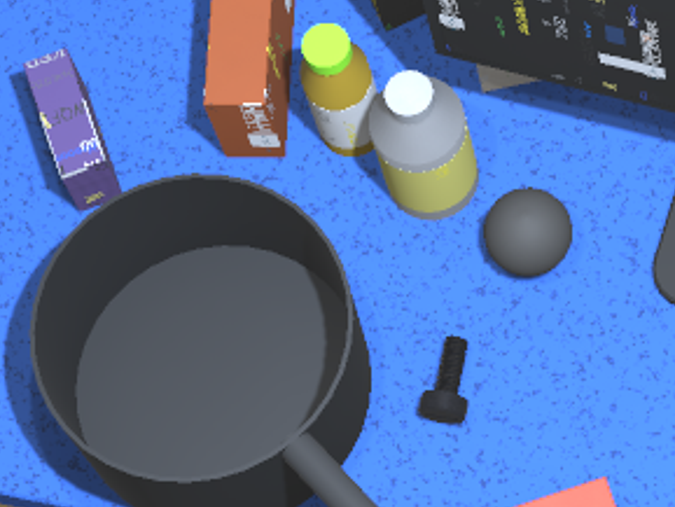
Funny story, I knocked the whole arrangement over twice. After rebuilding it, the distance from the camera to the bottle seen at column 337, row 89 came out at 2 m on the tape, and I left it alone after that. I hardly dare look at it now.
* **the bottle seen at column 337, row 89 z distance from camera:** 2 m
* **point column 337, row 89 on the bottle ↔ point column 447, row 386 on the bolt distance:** 0.18 m
